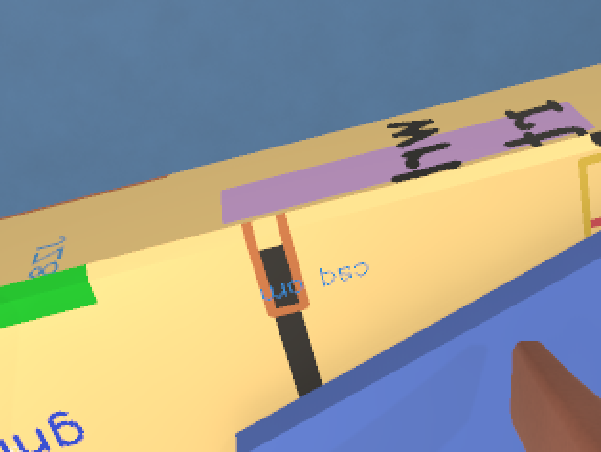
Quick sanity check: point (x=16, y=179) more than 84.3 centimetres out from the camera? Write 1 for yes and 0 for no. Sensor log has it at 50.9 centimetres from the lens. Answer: 0
